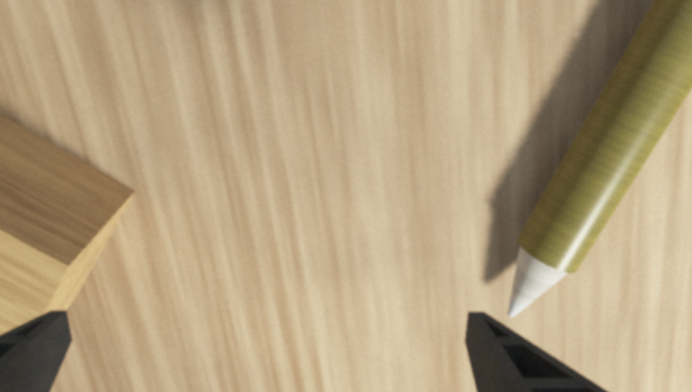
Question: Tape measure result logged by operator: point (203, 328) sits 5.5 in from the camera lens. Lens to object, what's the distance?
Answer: 5.5 in, going by the figure you gave.

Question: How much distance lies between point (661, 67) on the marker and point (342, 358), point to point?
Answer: 3.6 in

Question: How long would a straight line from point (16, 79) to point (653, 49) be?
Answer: It comes to 4.8 in.

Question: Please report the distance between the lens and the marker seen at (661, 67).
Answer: 4.1 in from the camera.

